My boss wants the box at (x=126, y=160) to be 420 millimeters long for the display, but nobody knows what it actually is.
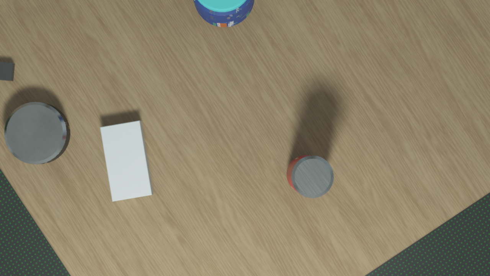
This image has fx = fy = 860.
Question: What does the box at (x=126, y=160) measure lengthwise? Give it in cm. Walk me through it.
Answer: Depth ≈ 117.7 cm
Endpoints: (120, 123), (132, 198)
Apparent size = √((132 − 120)² + (198 − 123)²) = 76 px
Actual size = depth × apparent size ÷ focal length = 117.7 × 76 ÷ 860 = 10.4 cm
